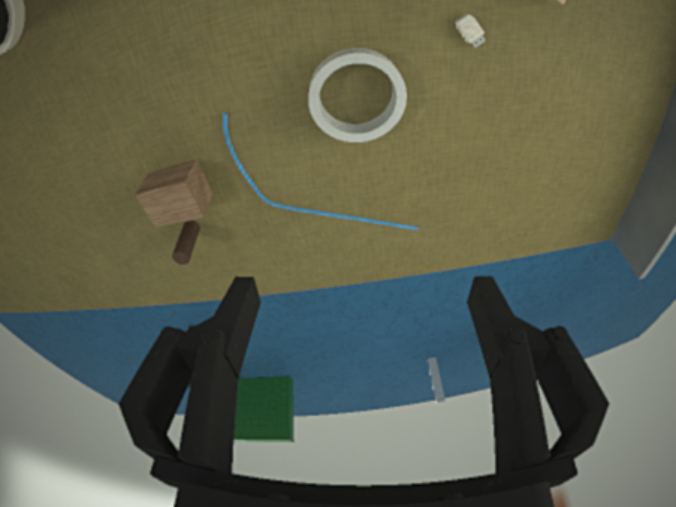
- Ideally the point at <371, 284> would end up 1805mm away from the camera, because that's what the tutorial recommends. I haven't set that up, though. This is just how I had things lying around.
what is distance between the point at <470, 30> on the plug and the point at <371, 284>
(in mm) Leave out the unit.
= 1772
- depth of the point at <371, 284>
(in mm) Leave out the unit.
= 1970
